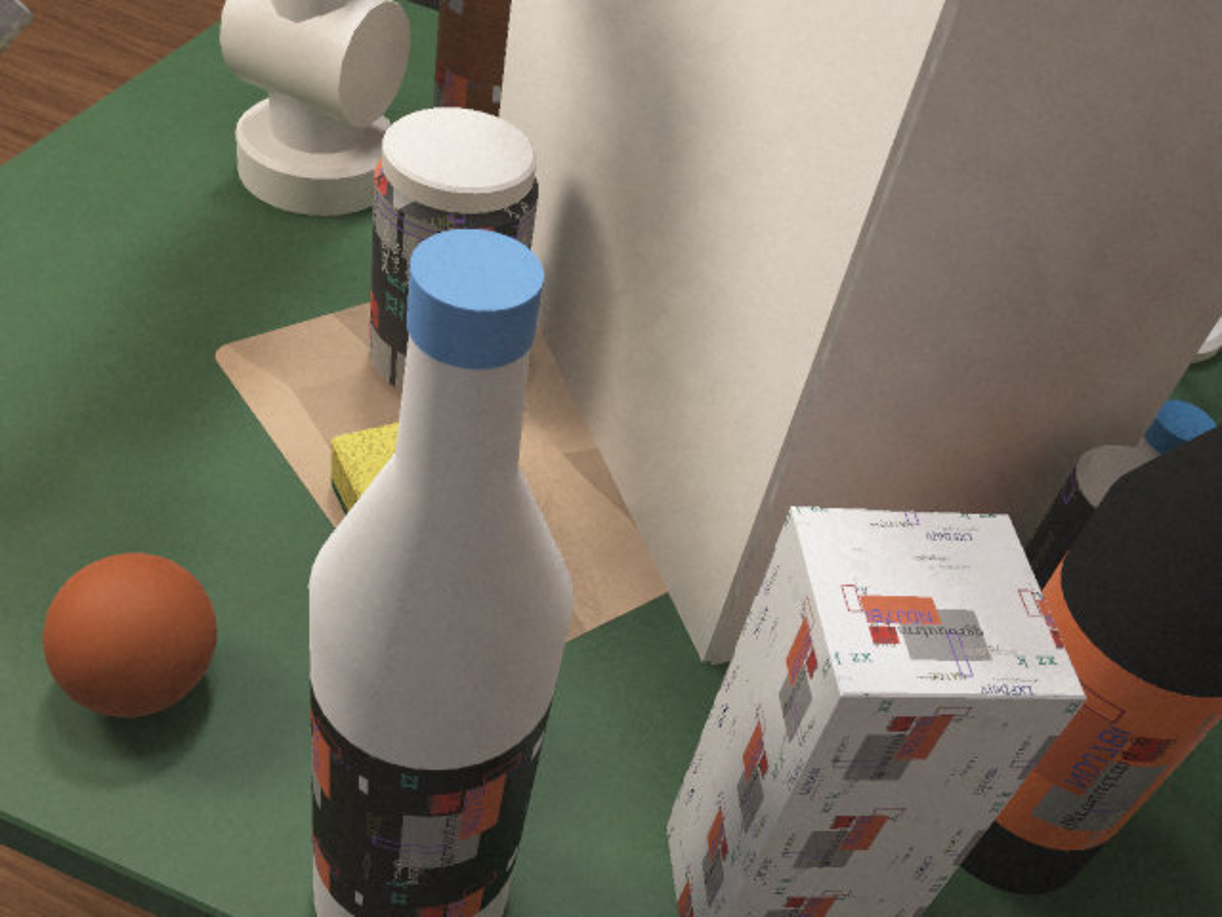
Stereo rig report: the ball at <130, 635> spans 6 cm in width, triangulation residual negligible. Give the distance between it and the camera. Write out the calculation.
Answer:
True size = 6.0 cm (your figure)
Opposite edges: (69, 695), (190, 574)
Size in pixels = sqrt((190 - 69)**2 + (695 - 574)**2) = 171 px
Focal length ~ 1230 px
Depth = focal length * true size / size in pixels = 1230 * 6.0 / 171 = 43.2 cm
